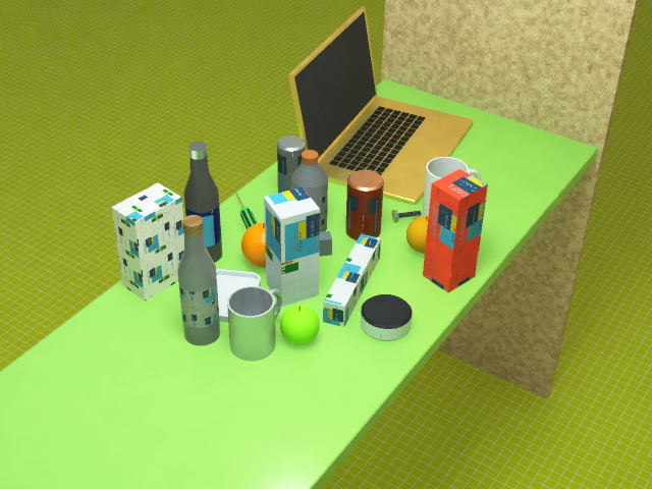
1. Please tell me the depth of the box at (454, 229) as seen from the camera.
The depth of the box at (454, 229) is 5.3 ft.
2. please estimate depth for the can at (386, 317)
The depth at the can at (386, 317) is 5.3 ft.
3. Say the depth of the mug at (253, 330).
The depth at the mug at (253, 330) is 5 ft.
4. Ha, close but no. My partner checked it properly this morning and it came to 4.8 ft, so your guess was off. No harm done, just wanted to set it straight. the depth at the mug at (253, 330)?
In camera coordinates, the mug at (253, 330) has a depth of 4.8 ft.
